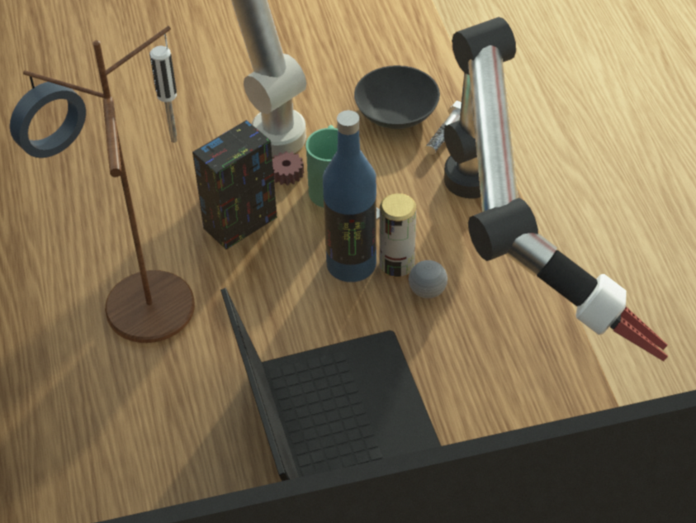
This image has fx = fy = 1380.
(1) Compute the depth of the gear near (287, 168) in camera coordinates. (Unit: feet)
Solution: Roughly 7.2 feet
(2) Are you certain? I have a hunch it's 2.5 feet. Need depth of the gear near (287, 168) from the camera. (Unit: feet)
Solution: Roughly 7.2 feet
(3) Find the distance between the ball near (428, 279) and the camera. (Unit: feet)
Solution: Roughly 6.6 feet
